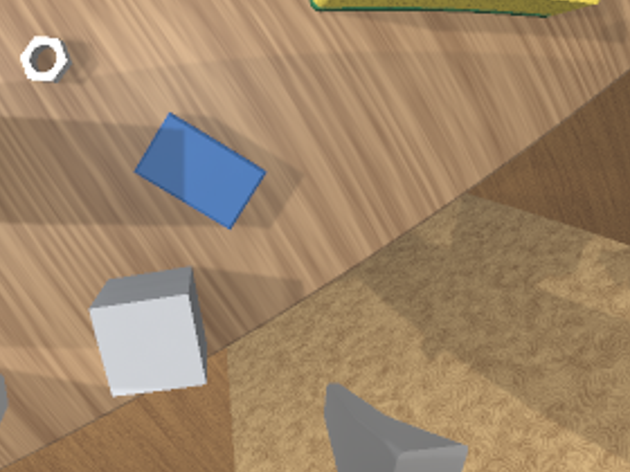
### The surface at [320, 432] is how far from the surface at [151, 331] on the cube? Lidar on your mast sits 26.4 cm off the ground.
Approx. 54.9 cm.

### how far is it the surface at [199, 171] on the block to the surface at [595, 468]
Approx. 43.4 cm.

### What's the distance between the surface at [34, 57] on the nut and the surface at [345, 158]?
Approx. 12.4 cm.

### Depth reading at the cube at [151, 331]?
Approx. 15.9 cm.

